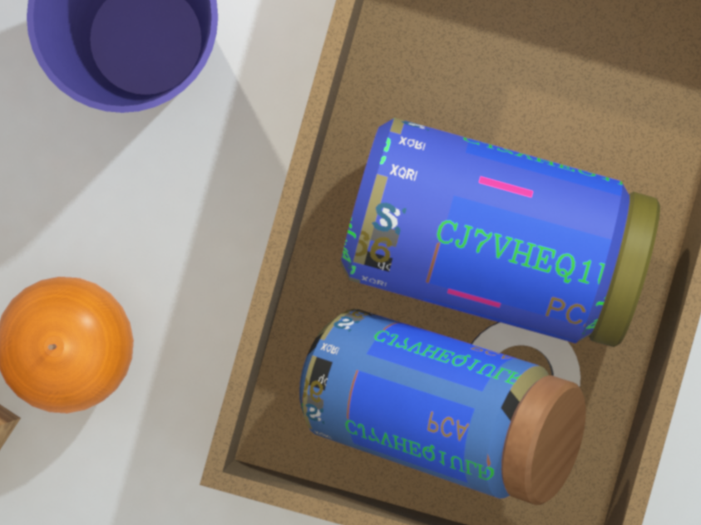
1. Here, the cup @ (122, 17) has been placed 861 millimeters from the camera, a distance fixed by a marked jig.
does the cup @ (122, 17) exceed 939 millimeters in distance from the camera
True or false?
False
